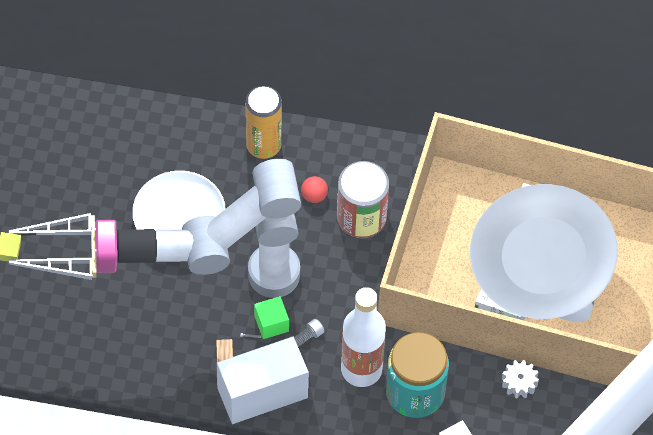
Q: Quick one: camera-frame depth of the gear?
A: 424 cm
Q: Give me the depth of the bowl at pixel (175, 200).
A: 440 cm
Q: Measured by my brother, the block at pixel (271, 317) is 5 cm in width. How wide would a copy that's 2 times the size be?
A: 10 cm
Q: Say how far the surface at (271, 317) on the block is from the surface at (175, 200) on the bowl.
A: 28 cm
